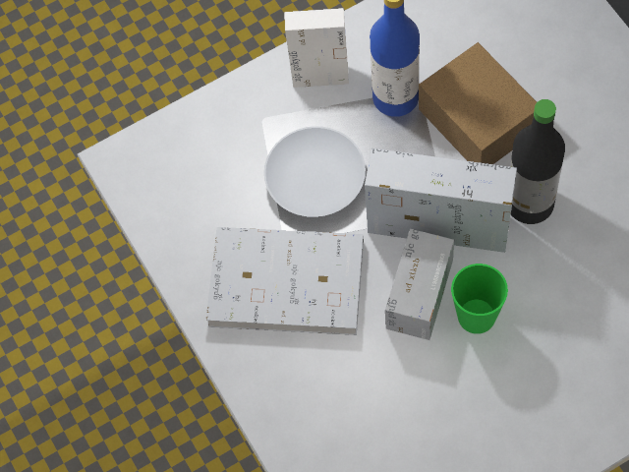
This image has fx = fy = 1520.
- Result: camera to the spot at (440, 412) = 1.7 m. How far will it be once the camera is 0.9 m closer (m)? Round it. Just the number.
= 0.8
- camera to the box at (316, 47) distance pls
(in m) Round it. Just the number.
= 1.8
